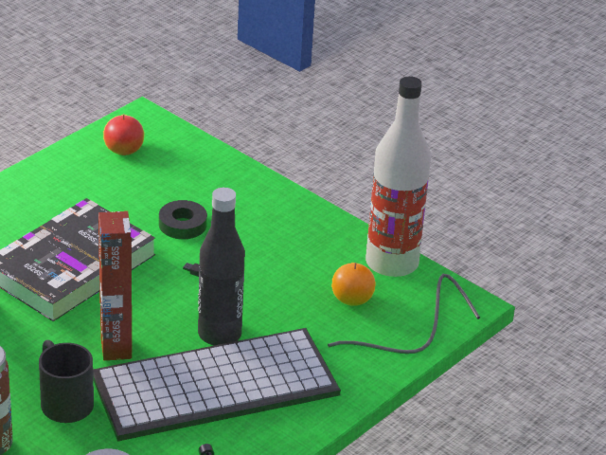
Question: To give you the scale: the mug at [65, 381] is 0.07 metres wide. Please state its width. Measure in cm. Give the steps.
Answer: Physical span ~ 7.0 cm (given)
No estimate is needed, so the answer is 7.0 cm.
